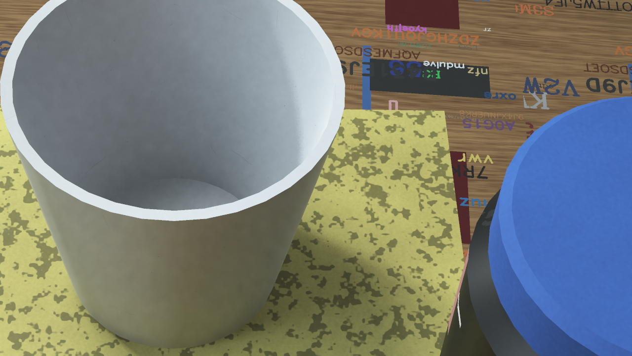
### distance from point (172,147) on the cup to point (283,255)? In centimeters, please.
5.8

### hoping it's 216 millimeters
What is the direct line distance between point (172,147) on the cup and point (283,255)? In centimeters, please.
5.8

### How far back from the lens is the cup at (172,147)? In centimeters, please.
44

